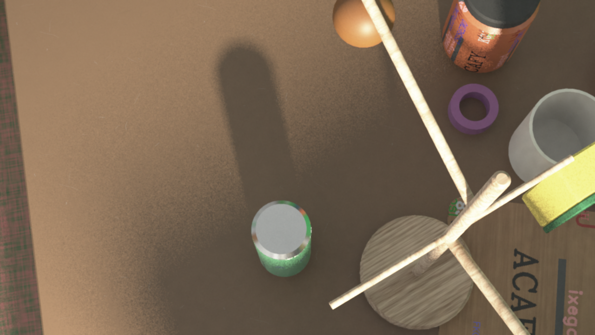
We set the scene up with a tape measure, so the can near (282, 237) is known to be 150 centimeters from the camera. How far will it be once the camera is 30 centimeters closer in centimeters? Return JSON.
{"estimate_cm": 120}
